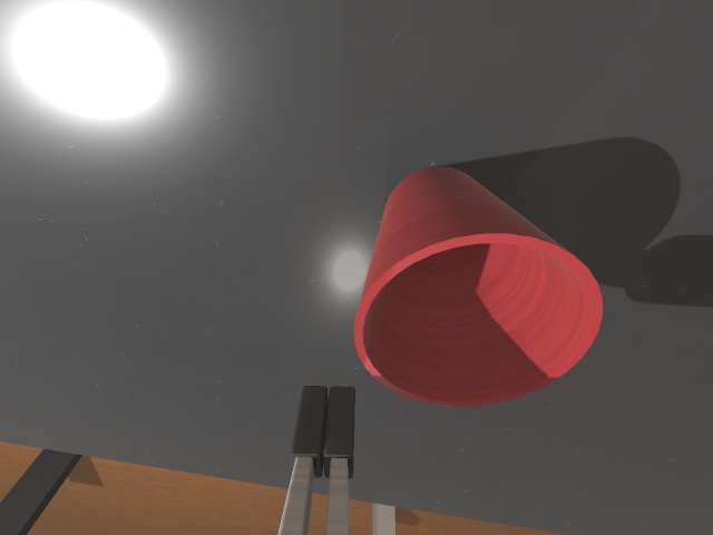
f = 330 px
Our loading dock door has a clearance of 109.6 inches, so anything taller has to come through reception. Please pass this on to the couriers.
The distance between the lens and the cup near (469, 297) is 6.7 inches.
